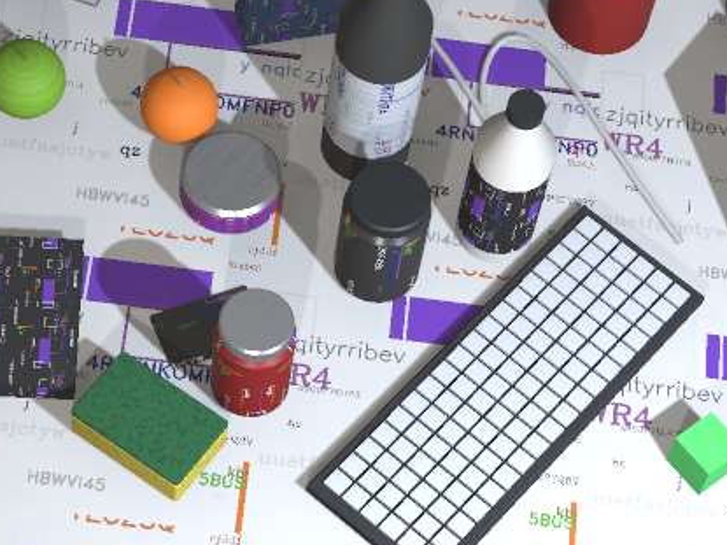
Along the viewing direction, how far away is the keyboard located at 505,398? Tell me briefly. Roughly 2.1 m.
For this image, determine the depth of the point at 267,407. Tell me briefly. Approximately 2.08 m.
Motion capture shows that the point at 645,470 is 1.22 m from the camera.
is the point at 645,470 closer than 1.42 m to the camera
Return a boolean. True
